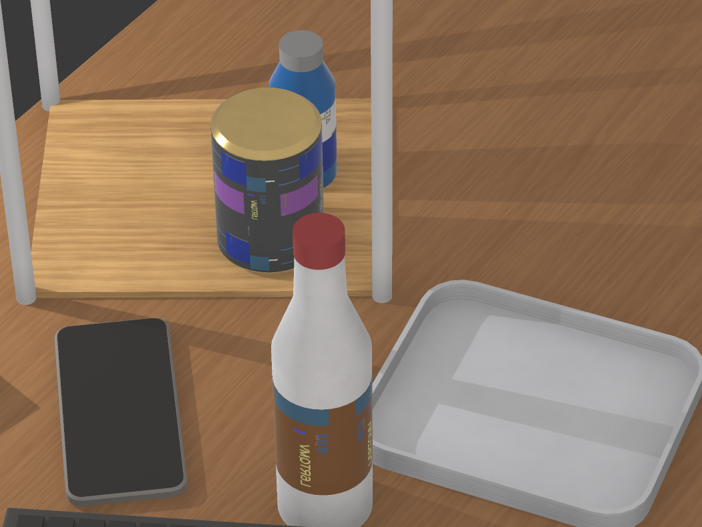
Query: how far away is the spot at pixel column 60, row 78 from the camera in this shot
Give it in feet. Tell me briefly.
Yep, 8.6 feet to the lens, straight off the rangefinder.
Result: 8.6 feet, as you mentioned.
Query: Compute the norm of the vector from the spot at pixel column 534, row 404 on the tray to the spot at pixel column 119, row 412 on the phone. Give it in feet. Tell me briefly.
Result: 1 foot
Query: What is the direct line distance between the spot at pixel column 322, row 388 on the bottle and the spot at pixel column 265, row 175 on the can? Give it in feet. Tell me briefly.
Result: 0.8 feet
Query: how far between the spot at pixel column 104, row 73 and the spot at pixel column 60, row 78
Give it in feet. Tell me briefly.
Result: 1.5 feet
